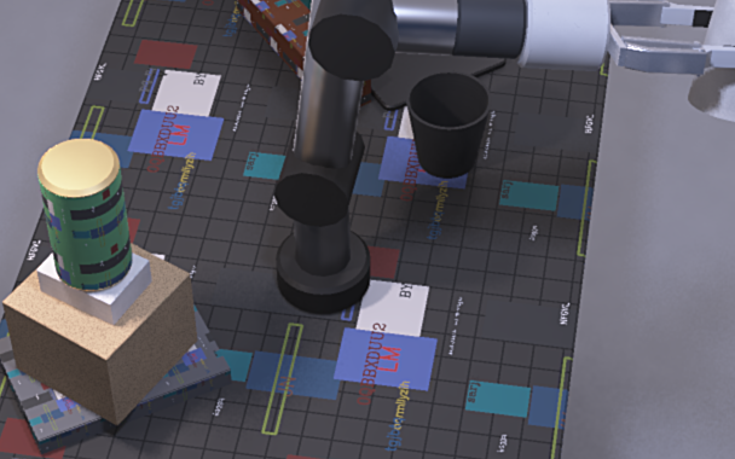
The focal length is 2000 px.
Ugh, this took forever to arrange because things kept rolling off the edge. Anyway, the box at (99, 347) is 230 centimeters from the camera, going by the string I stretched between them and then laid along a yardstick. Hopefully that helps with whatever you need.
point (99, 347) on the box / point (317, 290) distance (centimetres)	32
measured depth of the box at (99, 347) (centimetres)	230
